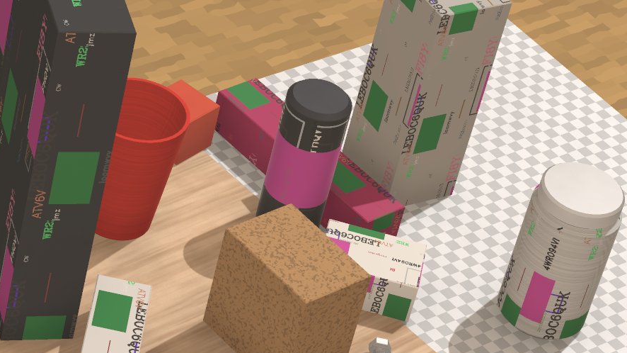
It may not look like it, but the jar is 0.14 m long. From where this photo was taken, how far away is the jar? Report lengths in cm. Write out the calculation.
Physical span = 14.0 cm (given)
Edge pixels: (533, 336), (591, 166)
Span in the image = sqrt((591 - 533)^2 + (336 - 166)^2) = 180 px
Focal length: about 2740 px
Distance = focal length * physical span / span in the image = 2740 * 14.0 / 180 = 213.1 cm
